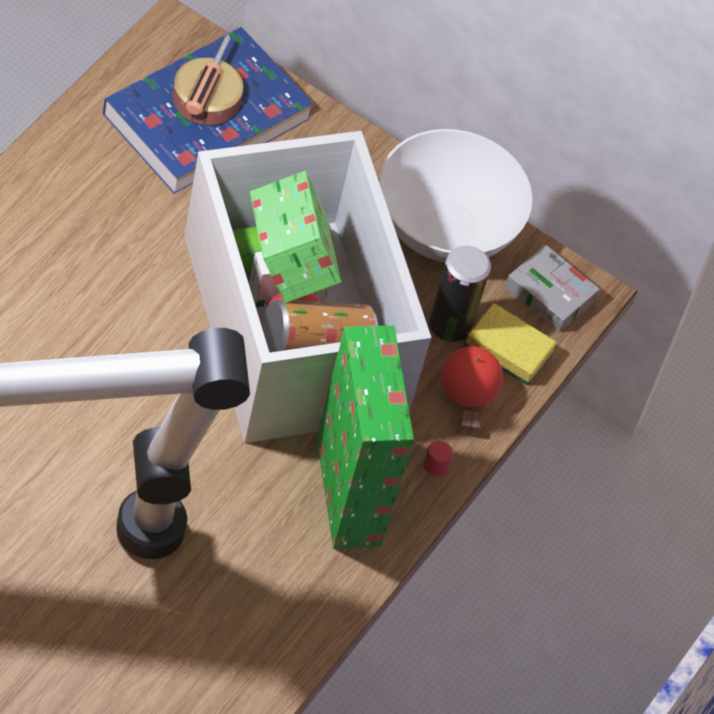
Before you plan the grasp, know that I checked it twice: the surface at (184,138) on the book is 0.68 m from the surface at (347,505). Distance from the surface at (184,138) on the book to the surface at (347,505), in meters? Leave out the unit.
0.68
